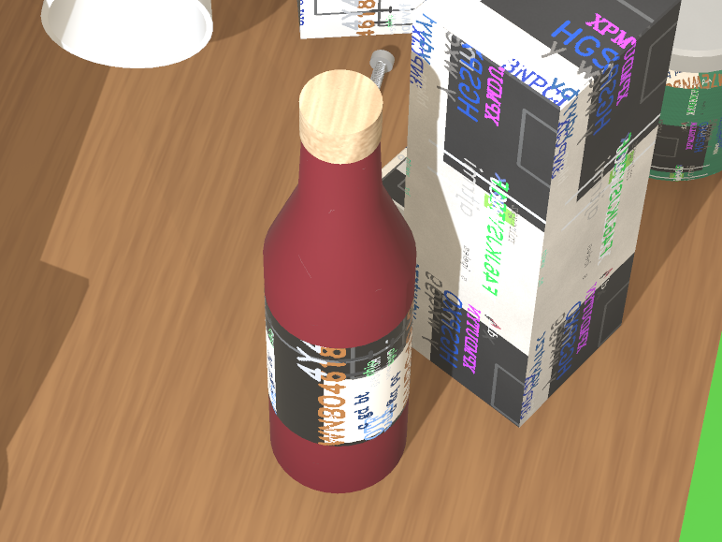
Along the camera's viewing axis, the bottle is 88.8 centimeters out.
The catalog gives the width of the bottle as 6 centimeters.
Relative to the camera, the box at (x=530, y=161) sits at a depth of 90.6 centimeters.
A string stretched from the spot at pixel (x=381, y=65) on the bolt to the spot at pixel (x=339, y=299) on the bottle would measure 27.6 centimeters.
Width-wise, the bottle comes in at 6 centimeters.
